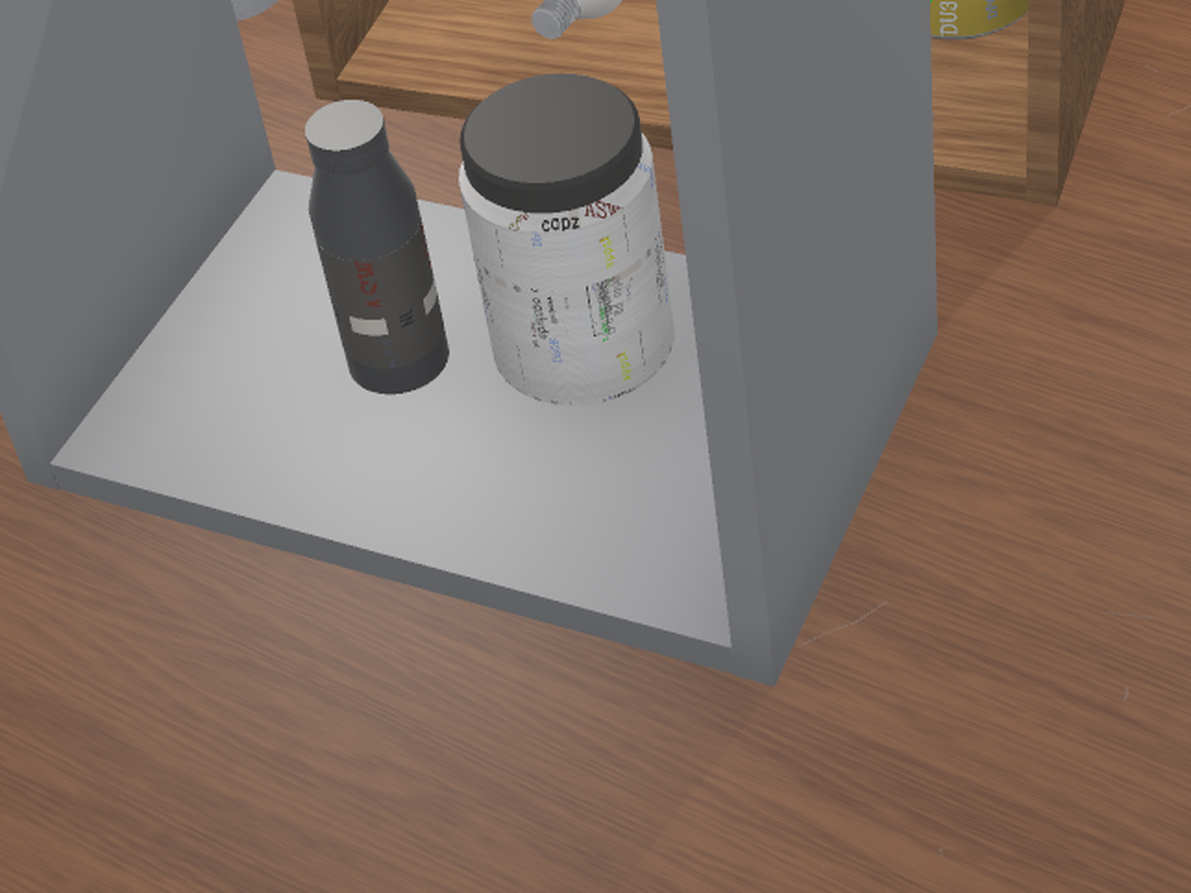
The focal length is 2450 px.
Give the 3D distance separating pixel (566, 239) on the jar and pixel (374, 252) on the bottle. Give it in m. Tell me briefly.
Around 0.08 metres.

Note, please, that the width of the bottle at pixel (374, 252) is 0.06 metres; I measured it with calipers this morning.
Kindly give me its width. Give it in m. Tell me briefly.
From what you told me, 0.06 metres.

